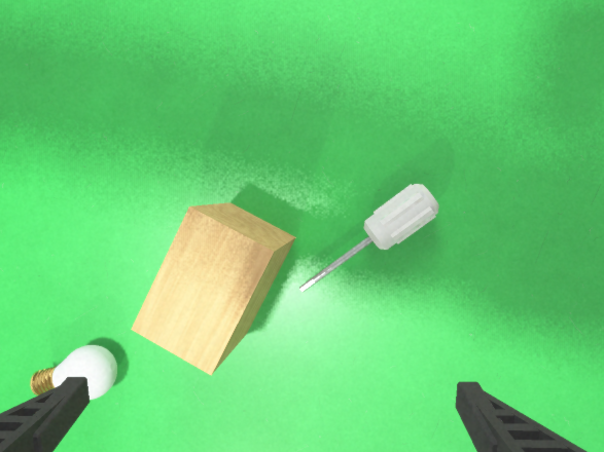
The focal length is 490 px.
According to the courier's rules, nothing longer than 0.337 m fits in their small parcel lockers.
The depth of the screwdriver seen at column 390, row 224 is 0.275 m.
